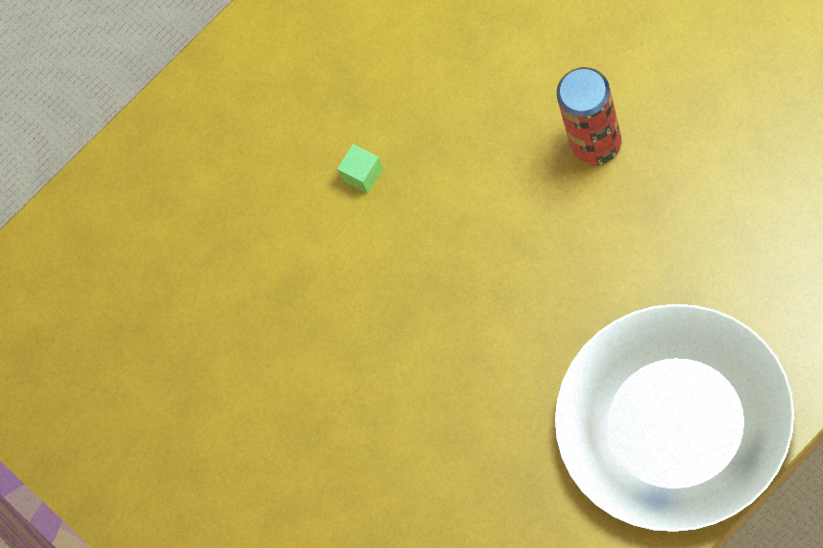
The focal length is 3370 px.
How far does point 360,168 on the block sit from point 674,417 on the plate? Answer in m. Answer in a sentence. As the crow flies, point 674,417 on the plate to point 360,168 on the block is 0.42 metres.
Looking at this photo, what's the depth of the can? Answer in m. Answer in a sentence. The can has a depth from the camera of 3.31 metres.
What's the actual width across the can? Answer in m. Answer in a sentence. Width-wise, the can comes in at 0.05 metres.
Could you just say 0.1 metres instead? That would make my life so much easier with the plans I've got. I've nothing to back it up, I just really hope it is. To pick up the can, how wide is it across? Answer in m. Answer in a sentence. The span of the can from edge to edge is 0.05 metres.
